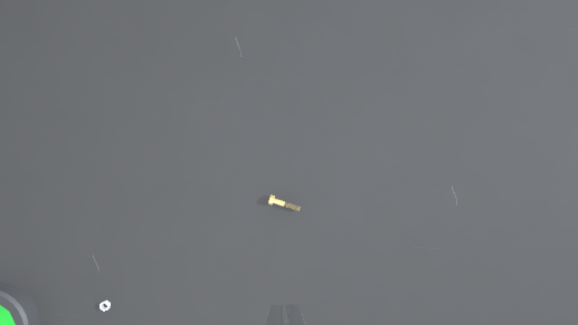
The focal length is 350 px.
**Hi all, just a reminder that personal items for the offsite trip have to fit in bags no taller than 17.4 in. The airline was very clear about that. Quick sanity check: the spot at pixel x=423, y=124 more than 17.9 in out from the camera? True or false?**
false

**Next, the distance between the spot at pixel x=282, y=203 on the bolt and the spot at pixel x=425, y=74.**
around 8.4 in

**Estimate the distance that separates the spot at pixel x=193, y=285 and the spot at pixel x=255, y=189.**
around 5.2 in

